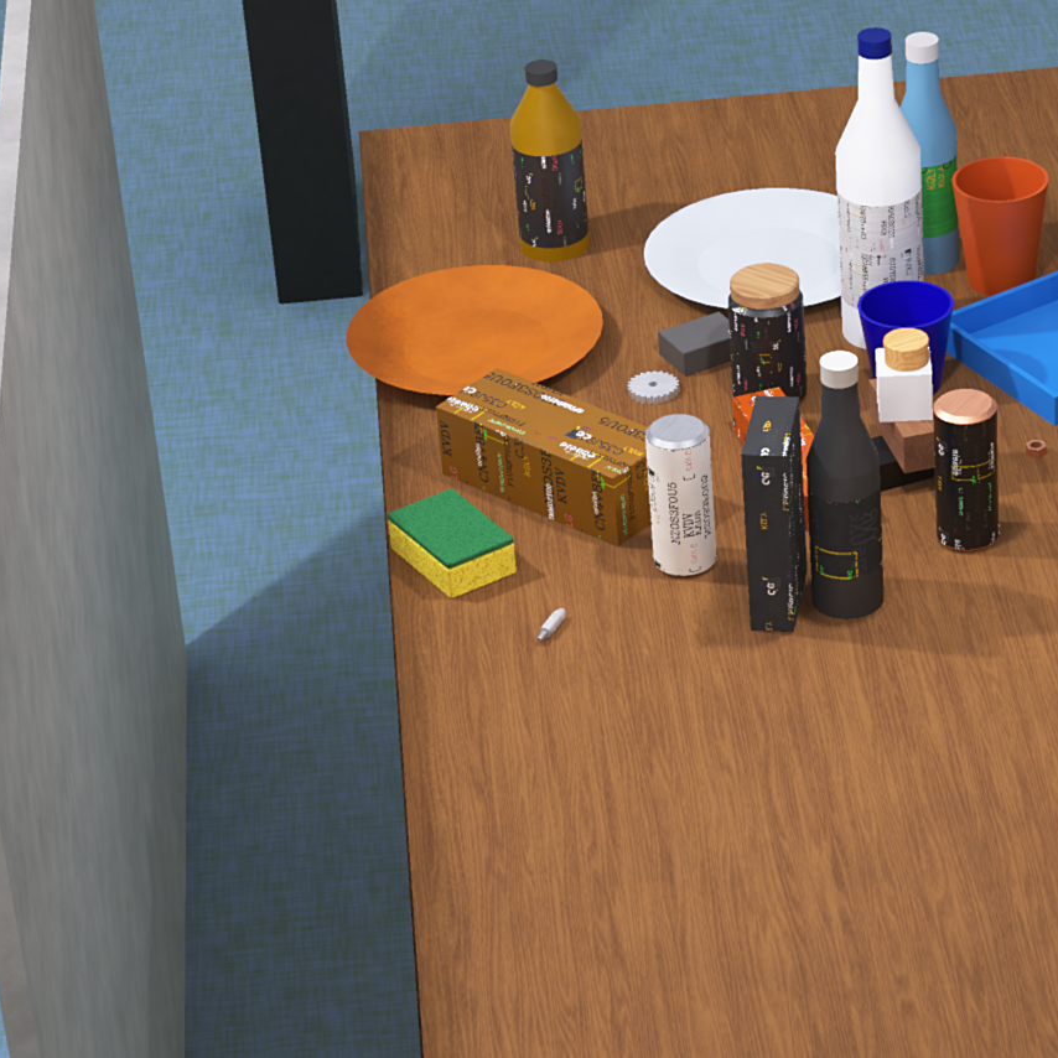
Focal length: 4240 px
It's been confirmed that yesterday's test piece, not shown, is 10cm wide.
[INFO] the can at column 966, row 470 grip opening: 5cm
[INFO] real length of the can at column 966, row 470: 14cm
